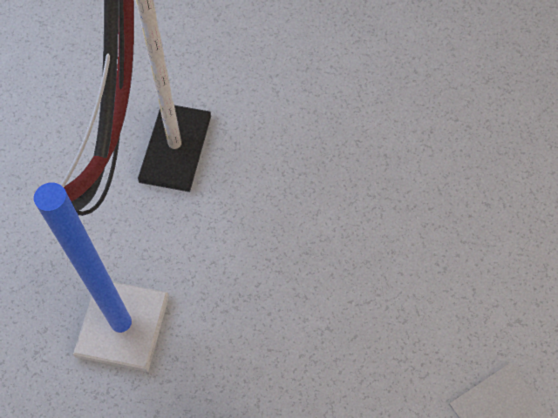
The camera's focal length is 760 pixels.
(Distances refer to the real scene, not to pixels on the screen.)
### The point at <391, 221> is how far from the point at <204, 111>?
255mm.

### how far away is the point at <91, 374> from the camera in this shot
768mm.

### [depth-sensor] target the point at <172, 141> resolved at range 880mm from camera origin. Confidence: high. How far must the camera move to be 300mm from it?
580mm.

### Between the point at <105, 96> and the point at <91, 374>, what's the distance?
322mm.

